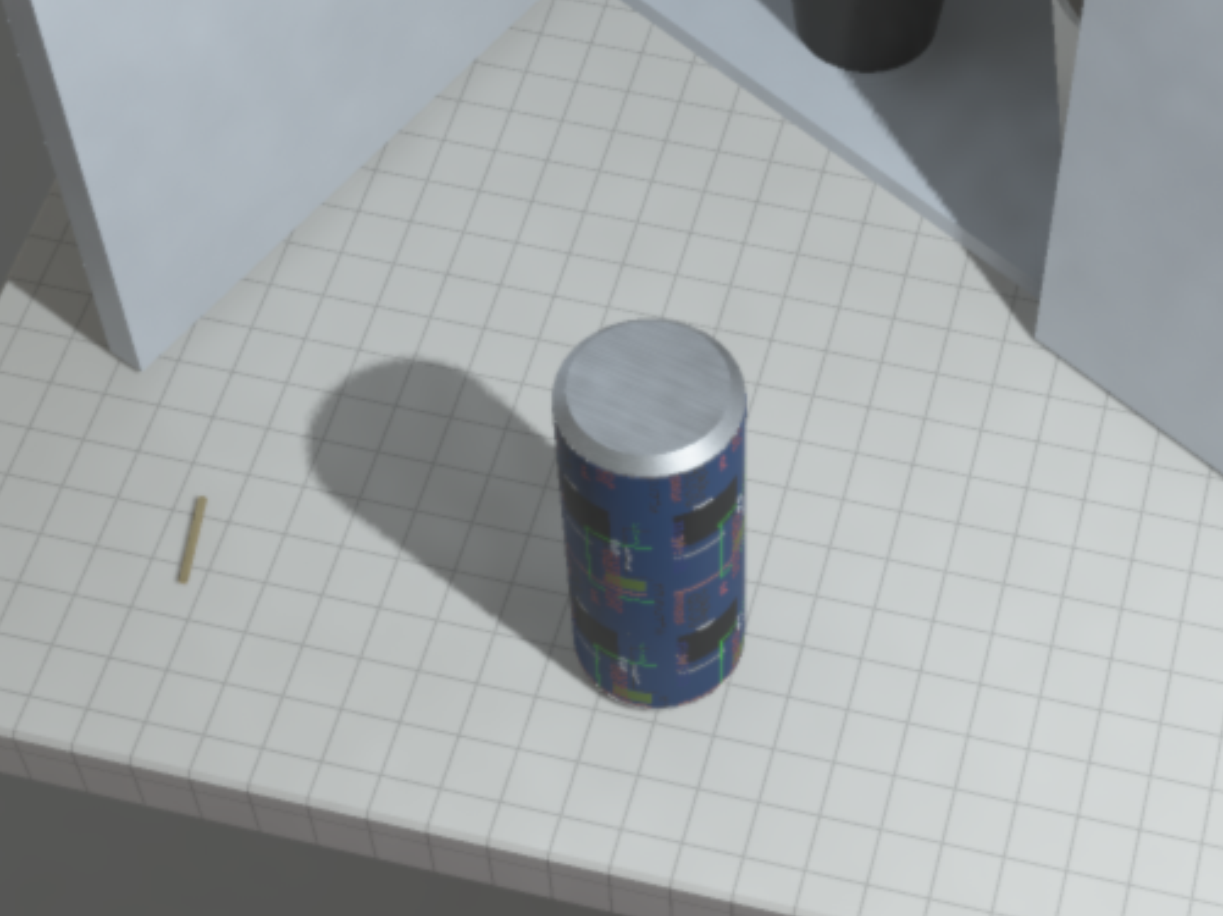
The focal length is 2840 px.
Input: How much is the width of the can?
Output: That'd be about 5.1 cm.
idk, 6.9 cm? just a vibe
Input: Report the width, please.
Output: Probably around 5.1 cm.
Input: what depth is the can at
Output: Depth: 77.2 cm.
